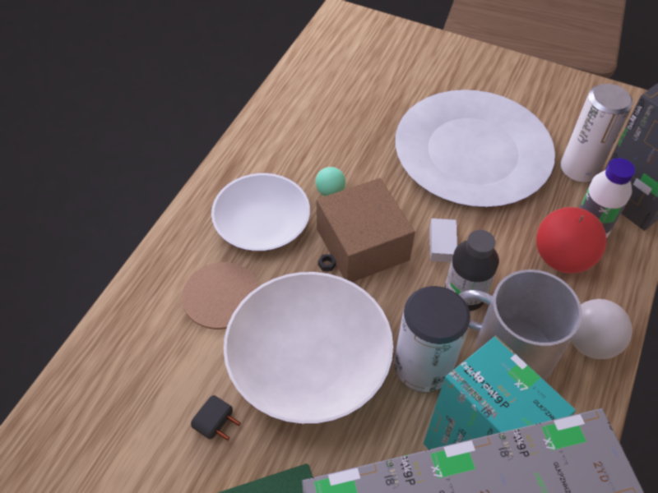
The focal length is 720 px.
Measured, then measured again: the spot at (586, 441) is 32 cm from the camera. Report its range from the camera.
32 cm

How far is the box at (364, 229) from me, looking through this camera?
61 cm

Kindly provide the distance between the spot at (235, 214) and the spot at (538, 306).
28.3 cm

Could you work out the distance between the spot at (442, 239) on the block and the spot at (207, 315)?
21.8 cm

